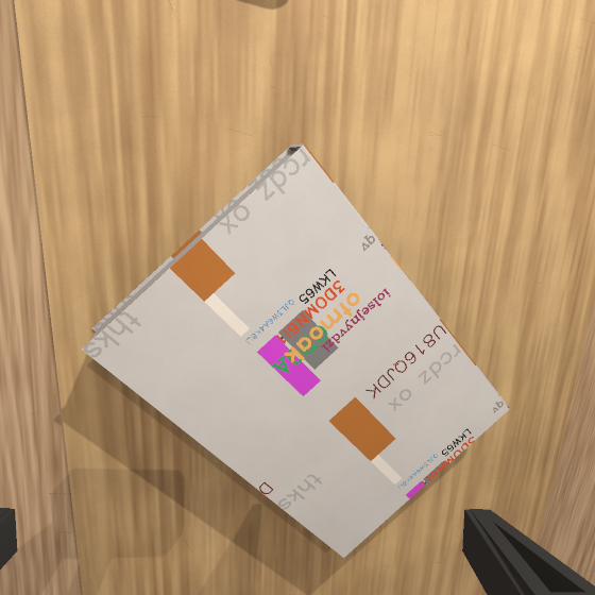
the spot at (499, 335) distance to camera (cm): 31.8
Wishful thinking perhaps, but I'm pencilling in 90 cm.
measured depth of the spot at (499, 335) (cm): 31.8
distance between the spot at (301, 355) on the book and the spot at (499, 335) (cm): 15.3
